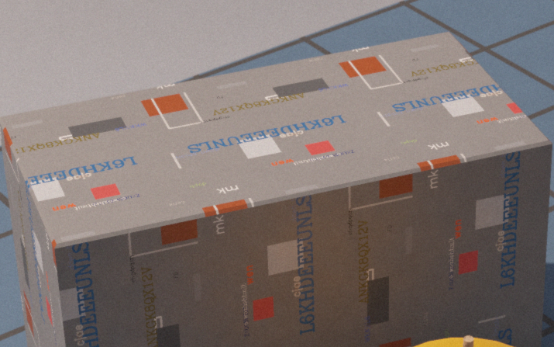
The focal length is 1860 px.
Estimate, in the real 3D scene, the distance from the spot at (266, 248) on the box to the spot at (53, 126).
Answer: 73 mm.
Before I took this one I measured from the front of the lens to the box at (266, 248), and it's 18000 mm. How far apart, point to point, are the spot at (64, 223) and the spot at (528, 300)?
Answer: 137 mm.
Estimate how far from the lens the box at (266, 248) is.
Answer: That 18000 mm doesn't fit this picture. I'd estimate 482 mm.
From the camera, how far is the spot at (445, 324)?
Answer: 516 mm.
